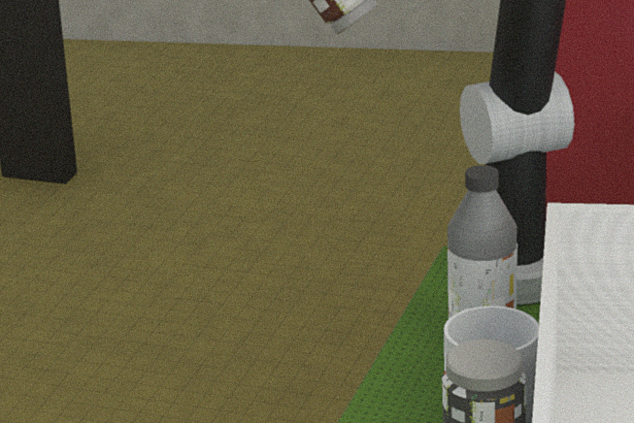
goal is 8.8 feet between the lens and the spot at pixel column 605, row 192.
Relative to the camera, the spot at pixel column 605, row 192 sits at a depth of 7.5 feet.
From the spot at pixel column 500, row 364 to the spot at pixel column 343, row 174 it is 8.6 feet.
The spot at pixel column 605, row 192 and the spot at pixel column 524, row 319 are 1.9 feet apart.
